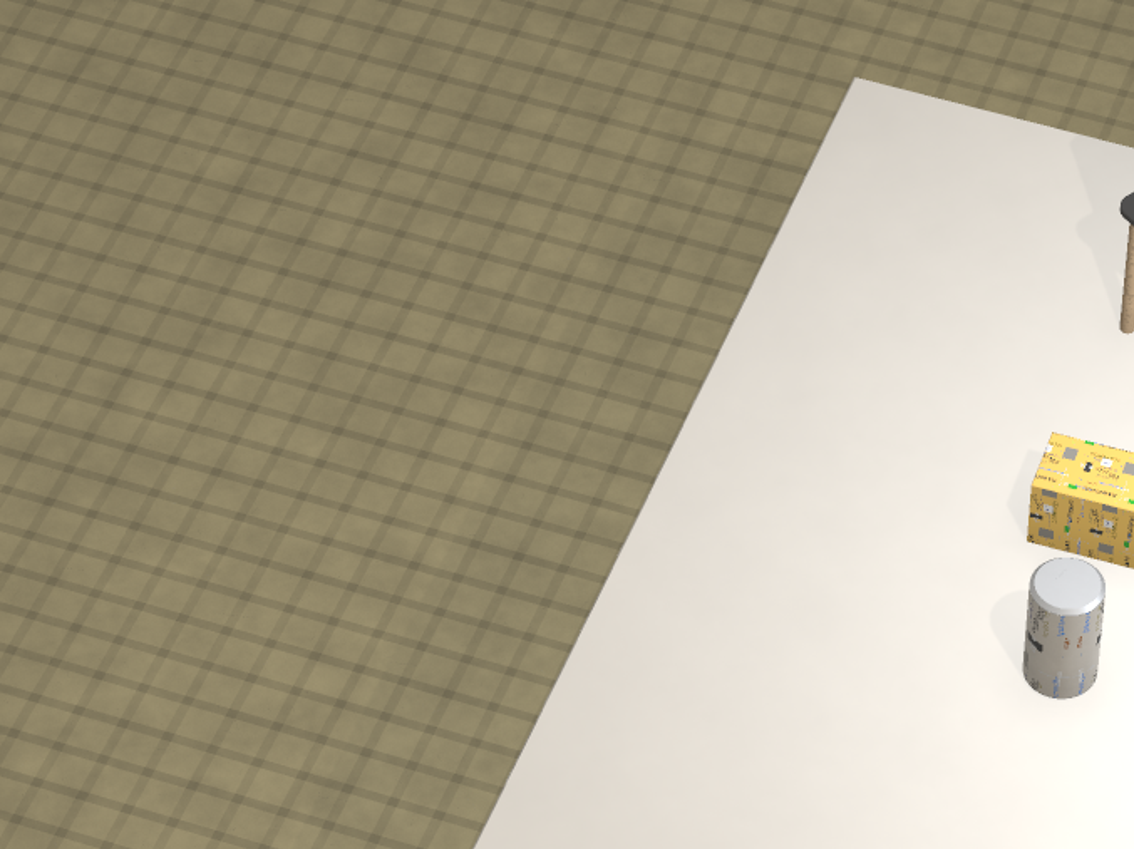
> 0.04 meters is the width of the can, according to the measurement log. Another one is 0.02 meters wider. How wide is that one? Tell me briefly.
That comes to 0.06 meters.
